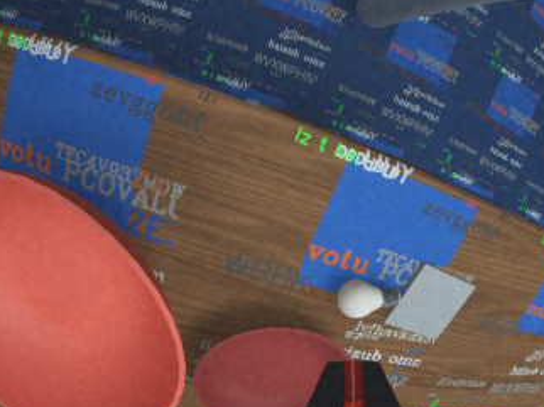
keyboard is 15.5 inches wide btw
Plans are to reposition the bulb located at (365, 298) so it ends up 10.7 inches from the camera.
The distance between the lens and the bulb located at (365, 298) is 7.9 inches.
